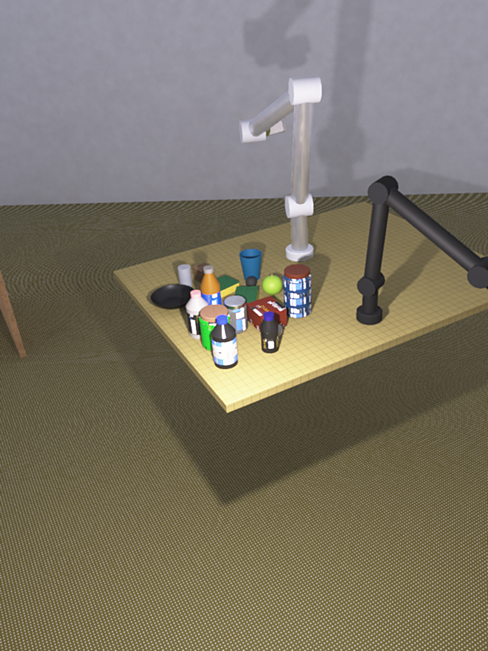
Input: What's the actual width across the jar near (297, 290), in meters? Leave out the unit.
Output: 0.08
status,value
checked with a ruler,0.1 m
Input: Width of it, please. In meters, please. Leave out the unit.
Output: 0.1
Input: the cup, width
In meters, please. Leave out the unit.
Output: 0.08
